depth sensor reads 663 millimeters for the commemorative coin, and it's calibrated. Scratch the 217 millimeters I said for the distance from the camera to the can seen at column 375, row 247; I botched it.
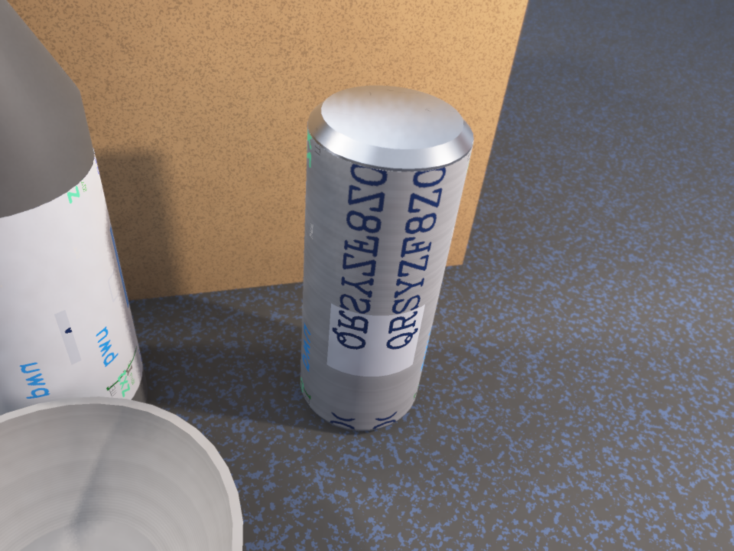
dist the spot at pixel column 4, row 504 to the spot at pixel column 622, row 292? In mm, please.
About 314 millimeters
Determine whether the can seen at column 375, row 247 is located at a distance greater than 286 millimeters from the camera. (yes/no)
No
